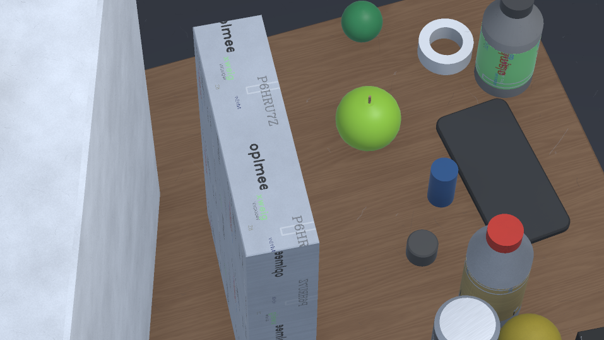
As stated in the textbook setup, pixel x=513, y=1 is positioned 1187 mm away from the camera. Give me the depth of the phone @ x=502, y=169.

1223 mm

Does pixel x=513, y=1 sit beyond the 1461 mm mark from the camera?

nope

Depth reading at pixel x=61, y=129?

833 mm

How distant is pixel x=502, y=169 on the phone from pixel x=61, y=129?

462 mm

